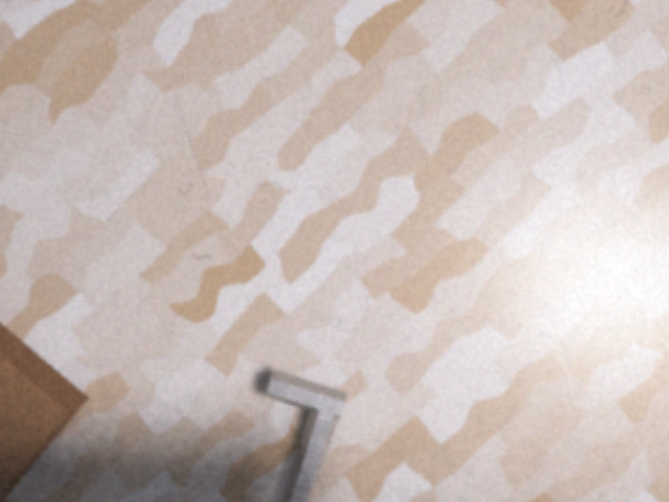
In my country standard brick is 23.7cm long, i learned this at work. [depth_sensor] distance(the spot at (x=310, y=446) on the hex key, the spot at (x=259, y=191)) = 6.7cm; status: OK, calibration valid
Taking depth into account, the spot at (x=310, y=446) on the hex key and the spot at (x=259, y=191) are 6.7cm apart.
